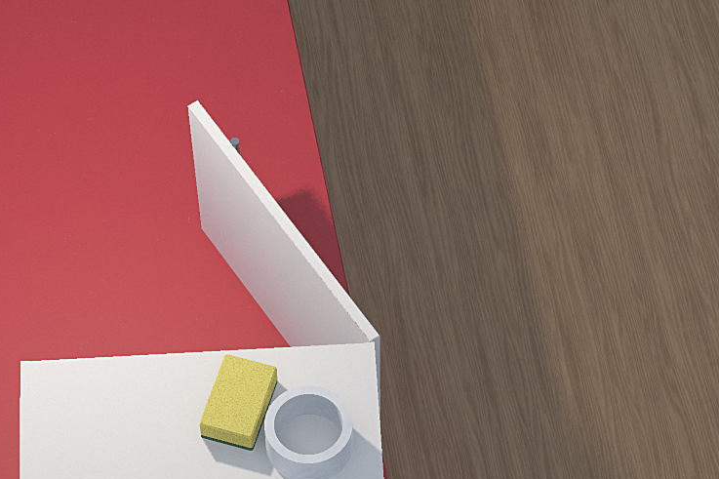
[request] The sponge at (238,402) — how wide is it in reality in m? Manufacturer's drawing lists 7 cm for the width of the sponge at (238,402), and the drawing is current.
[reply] 0.07 meters
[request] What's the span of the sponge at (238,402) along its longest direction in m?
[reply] 0.11 meters
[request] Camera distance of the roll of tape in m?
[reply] 3.3 meters
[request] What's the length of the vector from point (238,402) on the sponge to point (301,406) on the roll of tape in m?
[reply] 0.08 meters
